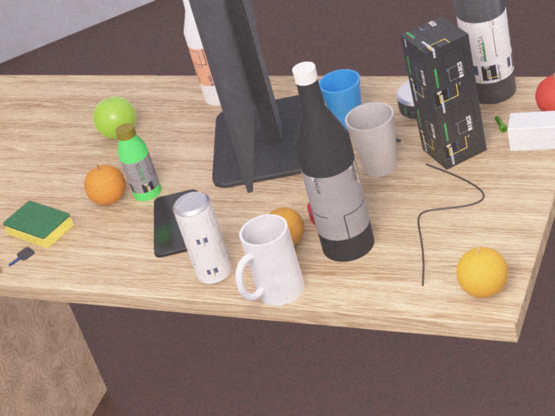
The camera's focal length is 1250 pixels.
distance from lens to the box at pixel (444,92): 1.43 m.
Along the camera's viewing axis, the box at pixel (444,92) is 1.43 m out.
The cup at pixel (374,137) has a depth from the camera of 1.47 m.
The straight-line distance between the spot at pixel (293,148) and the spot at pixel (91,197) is 0.26 m.
